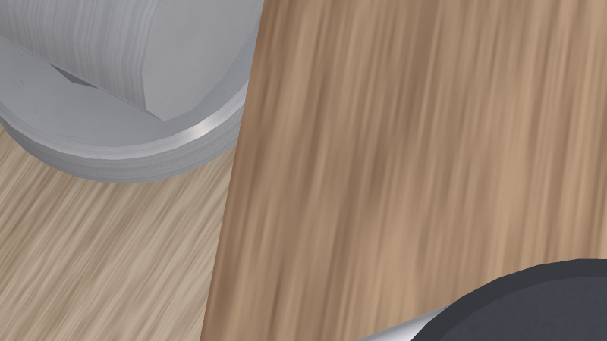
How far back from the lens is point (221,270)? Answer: 43.8 cm or so.
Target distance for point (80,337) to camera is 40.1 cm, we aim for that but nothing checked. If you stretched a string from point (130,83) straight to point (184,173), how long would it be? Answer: That's roughly 10.5 cm.
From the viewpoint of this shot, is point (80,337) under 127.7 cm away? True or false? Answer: True.
